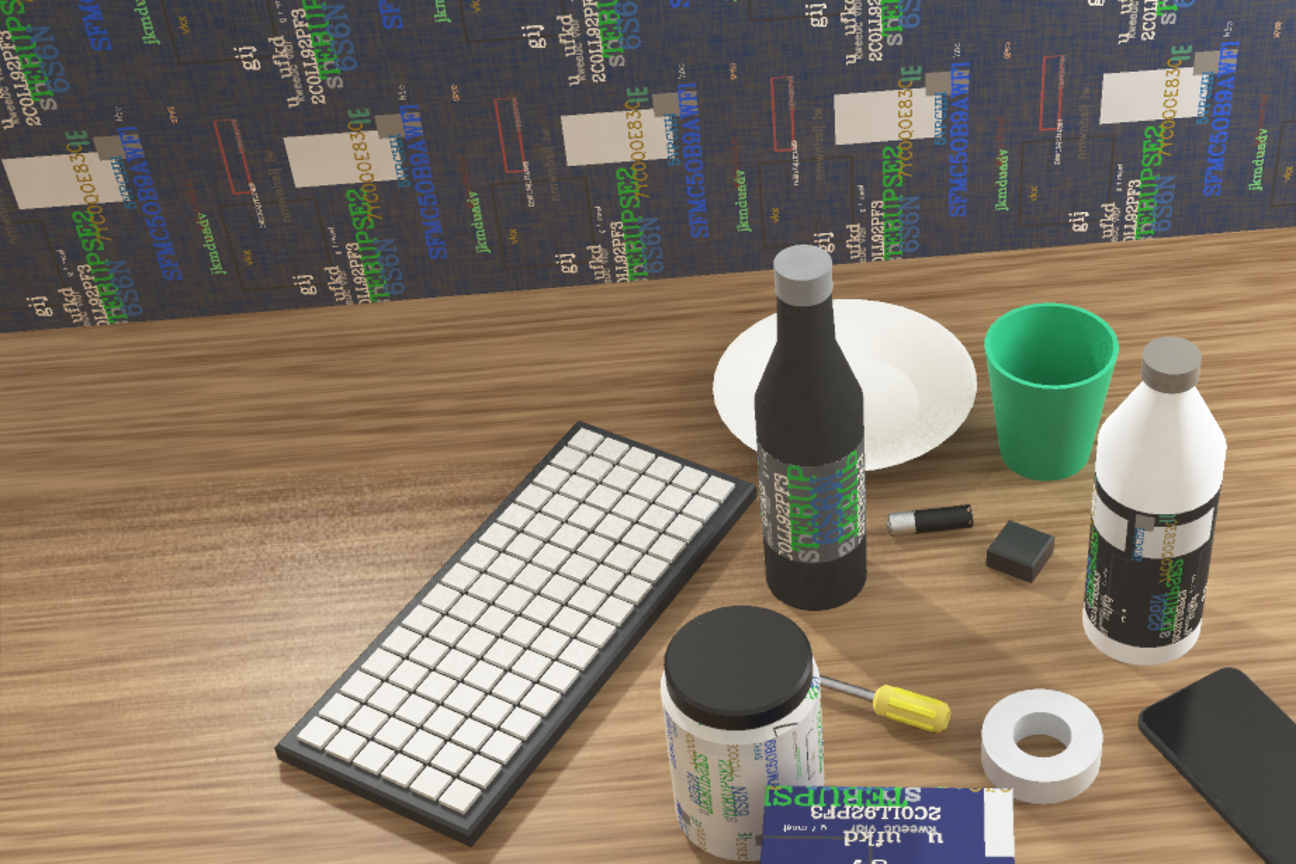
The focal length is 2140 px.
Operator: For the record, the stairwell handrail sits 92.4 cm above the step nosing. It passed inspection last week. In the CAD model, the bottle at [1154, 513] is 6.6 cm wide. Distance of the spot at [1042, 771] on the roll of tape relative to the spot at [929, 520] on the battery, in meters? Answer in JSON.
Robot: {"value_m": 0.206}
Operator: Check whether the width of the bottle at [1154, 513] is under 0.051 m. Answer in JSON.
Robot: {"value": false}
